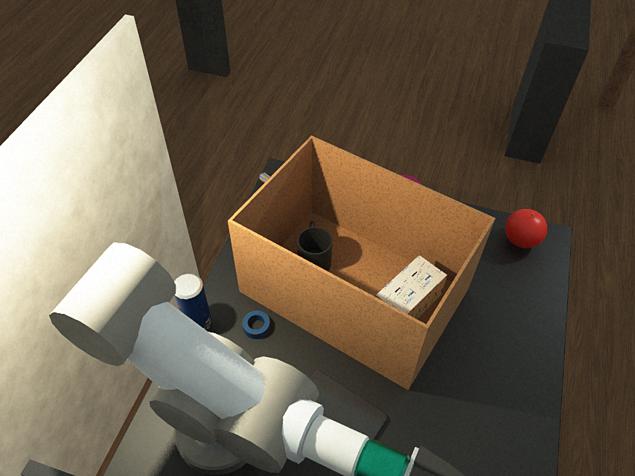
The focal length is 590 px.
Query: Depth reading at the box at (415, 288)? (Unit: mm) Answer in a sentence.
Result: Relative to the camera, the box at (415, 288) sits at a depth of 1102 mm.
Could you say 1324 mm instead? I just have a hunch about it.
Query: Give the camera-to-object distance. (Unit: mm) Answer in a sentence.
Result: Relative to the camera, the box at (415, 288) sits at a depth of 1102 mm.
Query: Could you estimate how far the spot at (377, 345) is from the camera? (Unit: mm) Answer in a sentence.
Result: Measured from the camera, the spot at (377, 345) is 1008 mm away.
